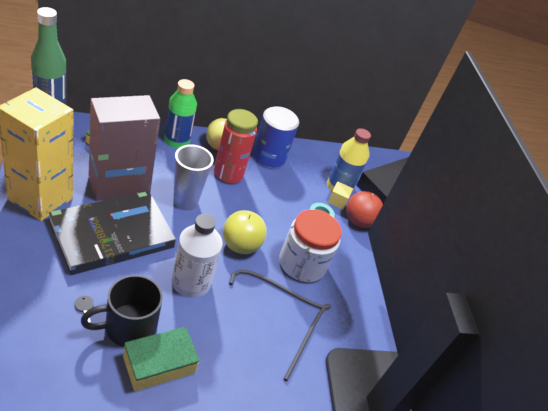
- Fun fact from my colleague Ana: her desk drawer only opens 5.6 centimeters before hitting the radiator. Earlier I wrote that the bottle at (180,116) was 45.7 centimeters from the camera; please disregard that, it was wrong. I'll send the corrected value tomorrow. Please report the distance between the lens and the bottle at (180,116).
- Approx. 111.4 centimeters
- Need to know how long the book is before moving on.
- Approx. 17.8 centimeters
